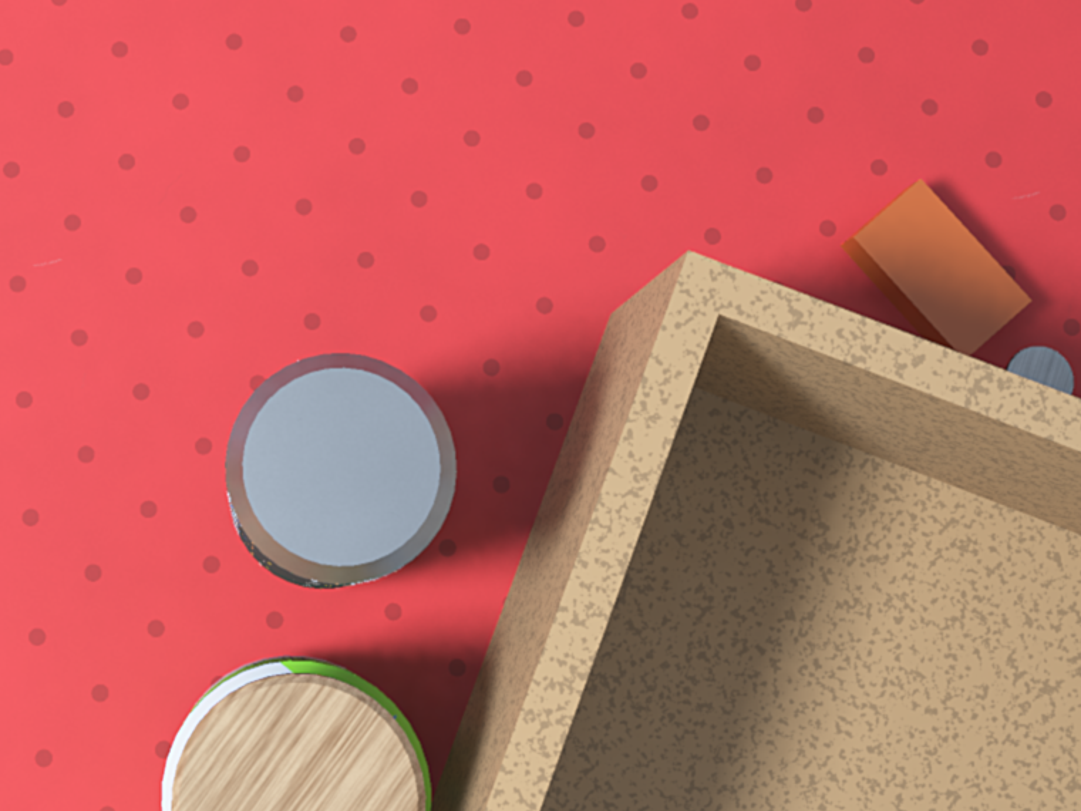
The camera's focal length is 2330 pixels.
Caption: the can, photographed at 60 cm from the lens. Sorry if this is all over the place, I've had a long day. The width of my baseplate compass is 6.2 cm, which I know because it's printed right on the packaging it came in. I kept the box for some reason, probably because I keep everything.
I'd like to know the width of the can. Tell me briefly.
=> 6 cm
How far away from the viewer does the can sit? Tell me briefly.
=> The stated value is 60 cm.
